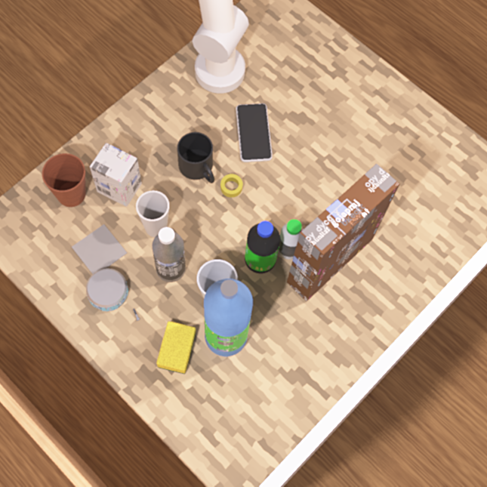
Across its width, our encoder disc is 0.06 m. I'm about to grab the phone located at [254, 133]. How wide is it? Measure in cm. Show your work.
Distance from the camera ≈ 186.8 cm
Endpoints: (239, 134), (269, 131)
Size in the image = sqrt((269 - 239)^2 + (134 - 131)^2) = 30 px
Focal length ≈ 820 px
Real size = distance from the camera * size in the image / focal length = 186.8 * 30 / 820 = 6.8 cm
